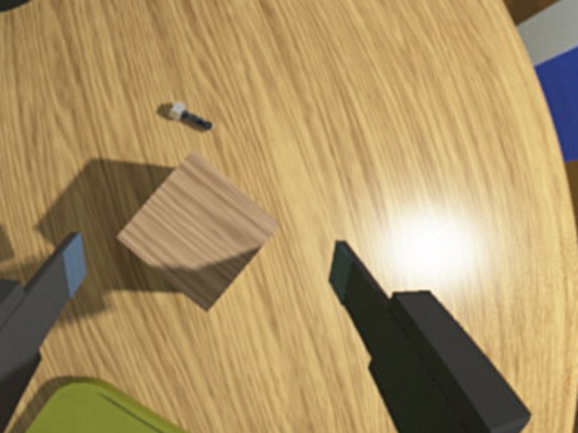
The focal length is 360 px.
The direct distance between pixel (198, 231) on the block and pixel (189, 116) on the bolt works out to 8.1 cm.
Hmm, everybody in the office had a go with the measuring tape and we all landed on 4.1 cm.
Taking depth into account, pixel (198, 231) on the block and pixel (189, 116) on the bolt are 4.1 cm apart.
